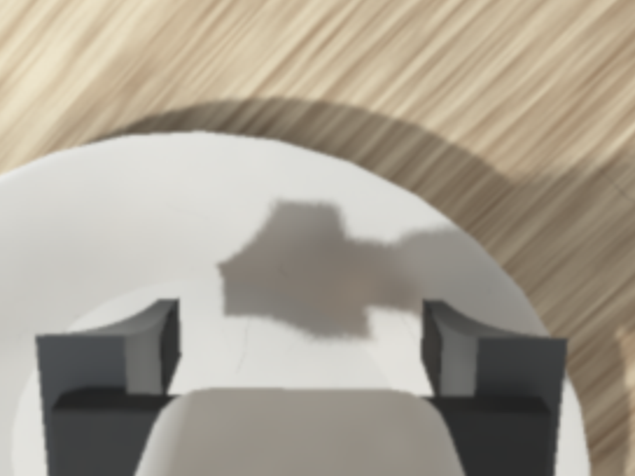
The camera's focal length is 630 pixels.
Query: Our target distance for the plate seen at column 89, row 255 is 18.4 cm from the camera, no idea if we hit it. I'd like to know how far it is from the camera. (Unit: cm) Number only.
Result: 17
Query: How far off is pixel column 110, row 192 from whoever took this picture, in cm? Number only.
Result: 15.7
